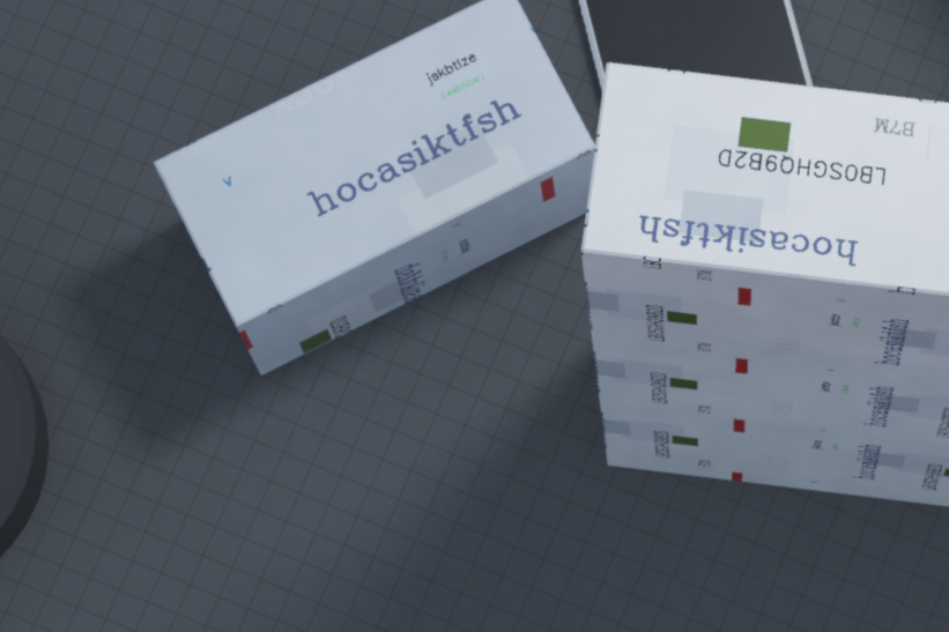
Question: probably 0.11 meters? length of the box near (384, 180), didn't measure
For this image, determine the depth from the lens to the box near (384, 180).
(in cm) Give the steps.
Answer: Physical size ~ 12.9 cm
Edges: (207, 268), (564, 90)
Apparent size = sqrt((564 - 207)**2 + (268 - 90)**2) = 399 px
Focal length ~ 3980 px
Depth = focal length * physical size / apparent size = 3980 * 12.9 / 399 = 128.7 cm
